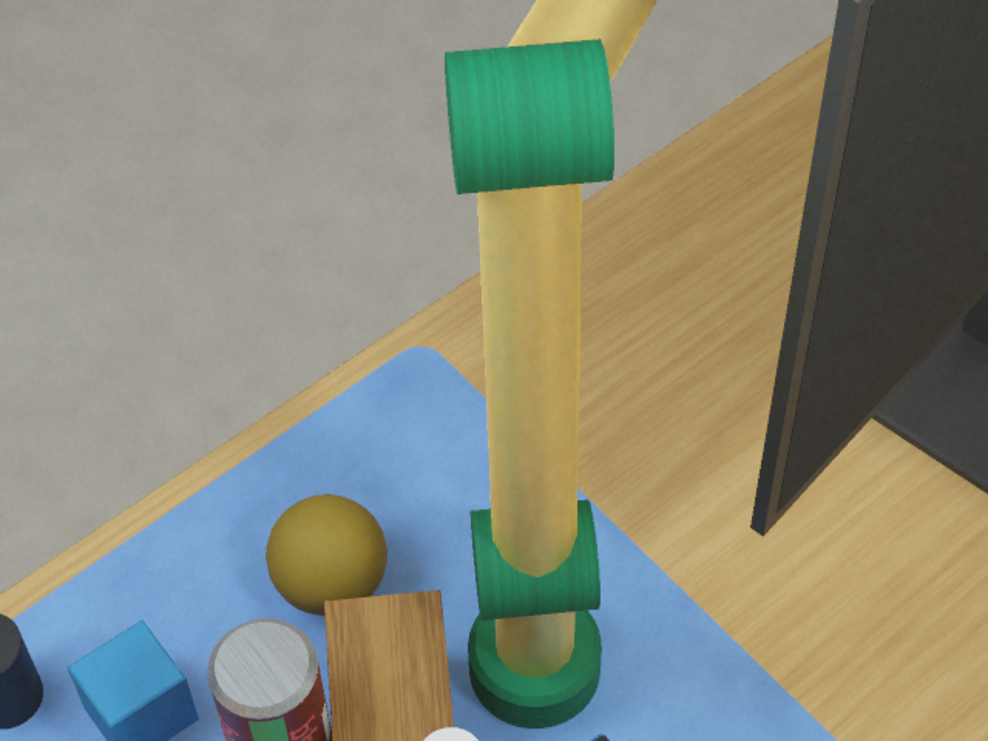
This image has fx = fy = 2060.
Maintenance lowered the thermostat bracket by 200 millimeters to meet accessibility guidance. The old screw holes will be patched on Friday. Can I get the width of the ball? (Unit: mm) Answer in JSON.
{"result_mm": 65}
